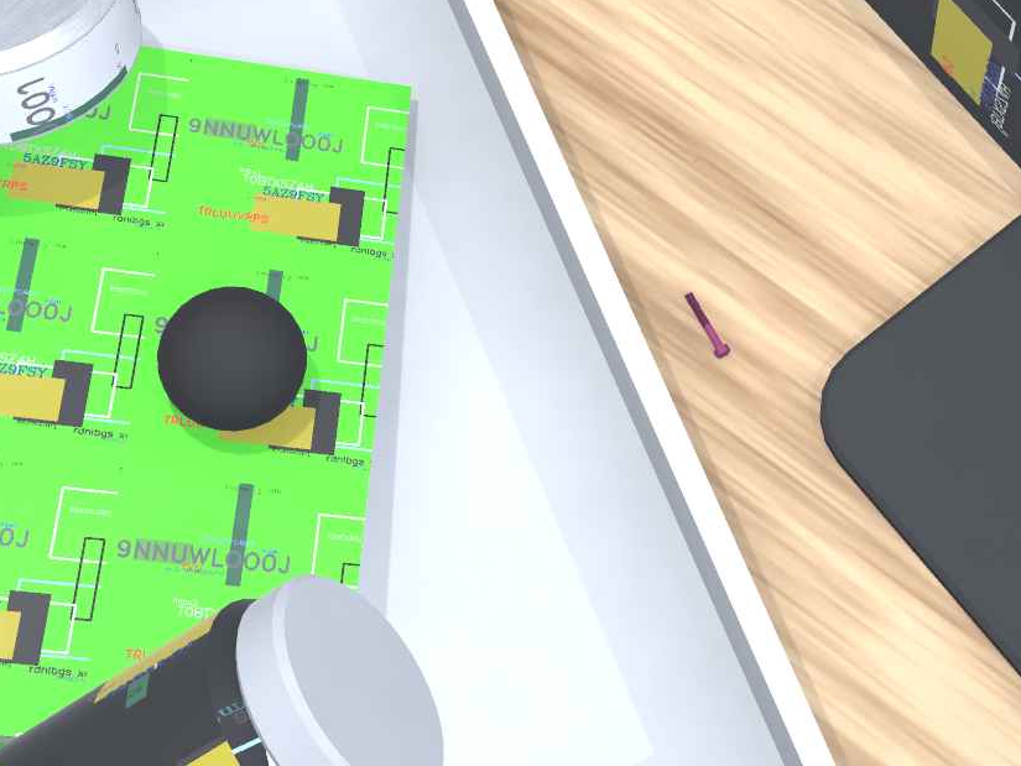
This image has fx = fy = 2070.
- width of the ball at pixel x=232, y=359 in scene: 4.2 centimeters
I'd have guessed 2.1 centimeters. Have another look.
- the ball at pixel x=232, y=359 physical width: 4.2 centimeters
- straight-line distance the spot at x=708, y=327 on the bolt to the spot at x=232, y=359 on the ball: 16.3 centimeters
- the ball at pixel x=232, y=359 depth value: 59 centimeters
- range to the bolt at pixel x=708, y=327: 68.3 centimeters
